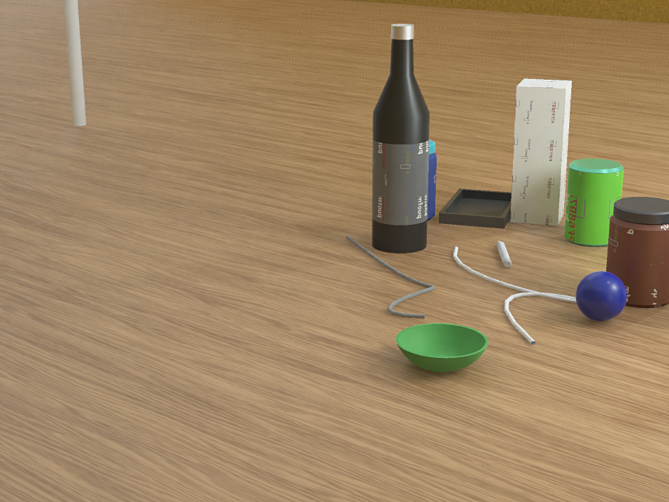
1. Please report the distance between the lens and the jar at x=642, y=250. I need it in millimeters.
1292 mm
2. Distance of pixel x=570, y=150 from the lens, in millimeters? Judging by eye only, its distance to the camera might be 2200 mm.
2140 mm
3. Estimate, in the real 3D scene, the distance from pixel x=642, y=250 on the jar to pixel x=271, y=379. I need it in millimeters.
466 mm
